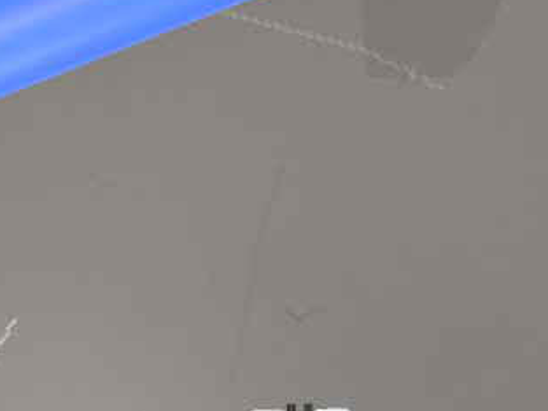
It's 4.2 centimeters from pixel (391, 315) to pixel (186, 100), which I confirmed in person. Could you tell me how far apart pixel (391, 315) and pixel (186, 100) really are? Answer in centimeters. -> 4.2 centimeters.
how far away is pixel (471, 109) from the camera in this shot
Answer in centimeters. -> 15.9 centimeters.
